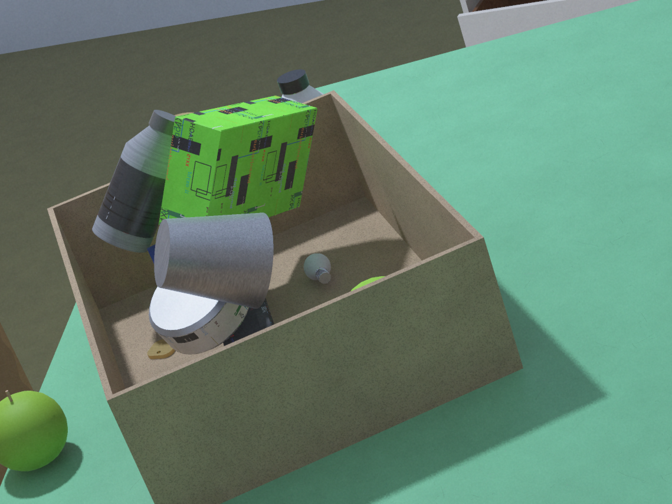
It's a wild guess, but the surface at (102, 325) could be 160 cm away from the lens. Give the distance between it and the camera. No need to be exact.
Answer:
The surface at (102, 325) sits about 140 cm away.
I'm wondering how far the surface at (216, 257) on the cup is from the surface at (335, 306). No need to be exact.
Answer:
They're about 13 cm apart.
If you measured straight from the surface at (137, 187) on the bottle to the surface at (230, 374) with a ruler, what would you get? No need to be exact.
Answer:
roughly 31 cm
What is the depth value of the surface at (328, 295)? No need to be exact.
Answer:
The surface at (328, 295) sits about 134 cm away.
